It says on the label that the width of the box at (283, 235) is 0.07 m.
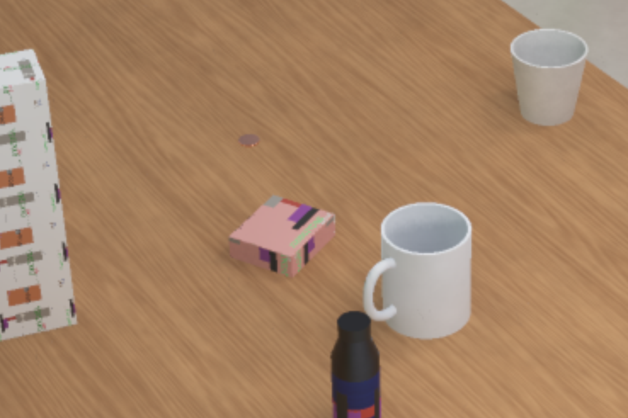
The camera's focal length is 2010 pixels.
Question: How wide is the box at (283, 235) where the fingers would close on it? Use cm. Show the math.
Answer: Actual span = 7.0 cm (your figure)
Answer: 7.0 cm
